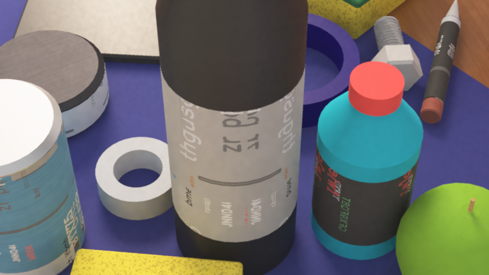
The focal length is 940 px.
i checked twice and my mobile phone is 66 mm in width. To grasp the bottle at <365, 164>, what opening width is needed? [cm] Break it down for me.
Depth ≈ 54.7 cm
Edge pixels: (315, 155), (417, 165)
Size in pixels = √((417 - 315)² + (165 - 155)²) = 102 px
Actual size = depth × size in pixels / focal length = 54.7 × 102 / 940 = 5.9 cm
